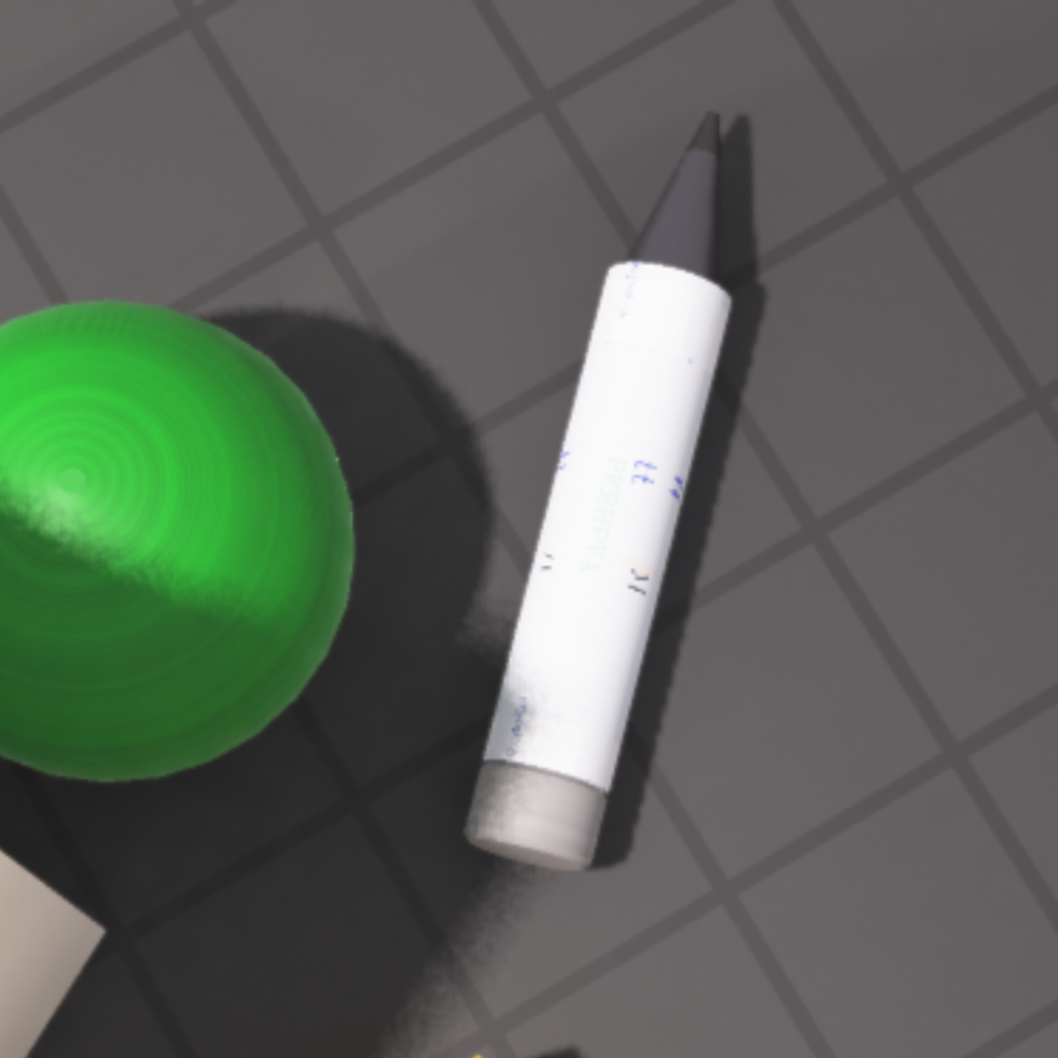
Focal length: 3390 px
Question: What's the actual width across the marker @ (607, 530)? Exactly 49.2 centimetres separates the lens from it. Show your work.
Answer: Distance = 49.2 cm (as stated)
Edges: (557, 471), (679, 502)
Size in pixels = sqrt((679 - 557)^2 + (502 - 471)^2) = 126 px
True size = distance * size in pixels / focal length = 49.2 * 126 / 3390 = 1.8 cm
